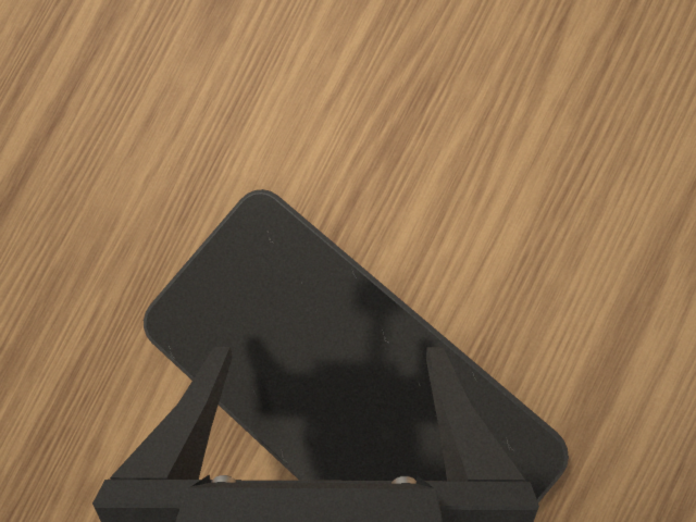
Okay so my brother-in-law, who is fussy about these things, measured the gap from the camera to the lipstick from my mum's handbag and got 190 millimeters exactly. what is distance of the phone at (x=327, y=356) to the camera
153 millimeters
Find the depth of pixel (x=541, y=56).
164 millimeters
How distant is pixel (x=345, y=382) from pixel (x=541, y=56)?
139 millimeters
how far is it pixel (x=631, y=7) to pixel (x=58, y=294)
242 millimeters
